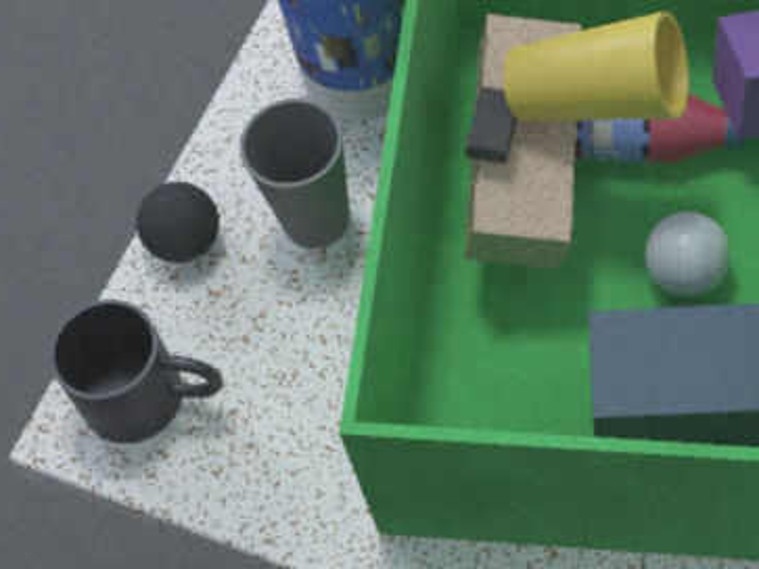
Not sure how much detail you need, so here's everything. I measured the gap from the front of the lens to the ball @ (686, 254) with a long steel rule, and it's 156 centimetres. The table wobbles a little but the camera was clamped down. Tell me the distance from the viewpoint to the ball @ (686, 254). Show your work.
Depth ≈ 156.0 cm (from the question)
Answer: 156.0 cm
